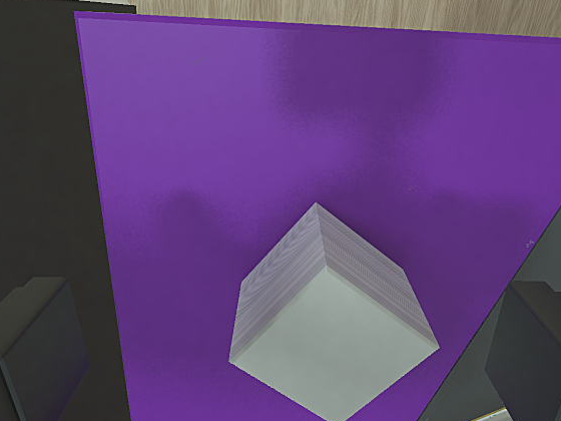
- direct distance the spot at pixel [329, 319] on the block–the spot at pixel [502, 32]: 87.2cm
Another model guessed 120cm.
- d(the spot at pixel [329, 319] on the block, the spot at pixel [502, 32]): 87.2cm
